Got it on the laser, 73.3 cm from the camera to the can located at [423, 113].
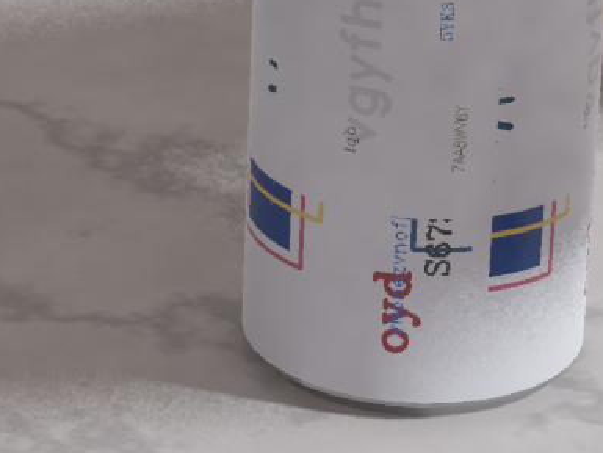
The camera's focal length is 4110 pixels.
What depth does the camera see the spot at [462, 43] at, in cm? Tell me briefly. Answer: Depth: 72.8 cm.
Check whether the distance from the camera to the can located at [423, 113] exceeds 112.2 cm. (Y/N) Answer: N
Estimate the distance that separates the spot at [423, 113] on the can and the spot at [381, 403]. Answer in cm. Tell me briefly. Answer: Straight line: 5.8 cm.
